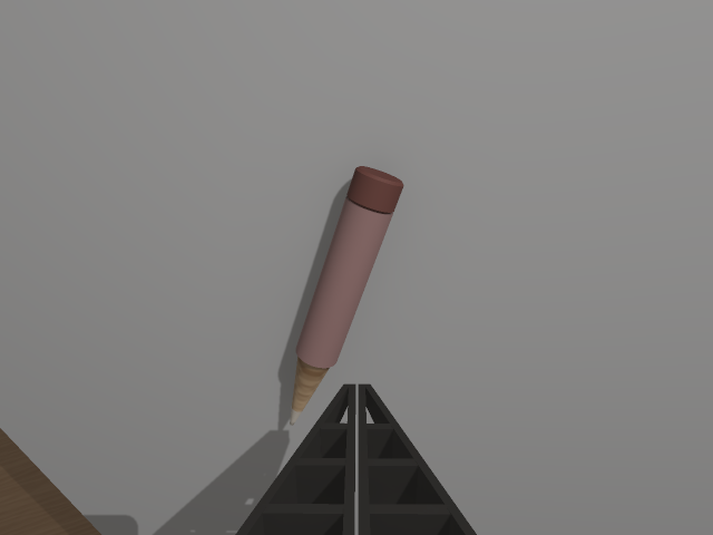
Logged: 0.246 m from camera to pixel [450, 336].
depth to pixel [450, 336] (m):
0.246
